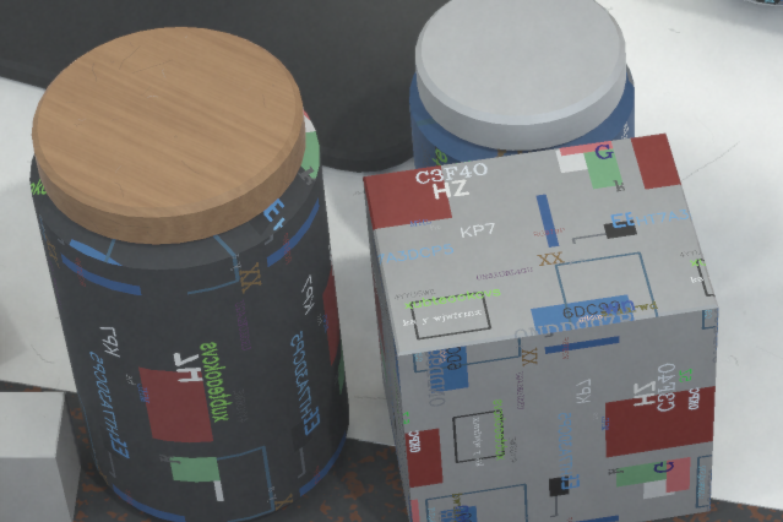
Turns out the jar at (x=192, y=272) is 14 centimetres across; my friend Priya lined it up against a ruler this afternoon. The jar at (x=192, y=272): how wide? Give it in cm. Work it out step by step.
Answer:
Actual span = 14.0 cm (given)
No estimate is needed, so the answer is 14.0 cm.
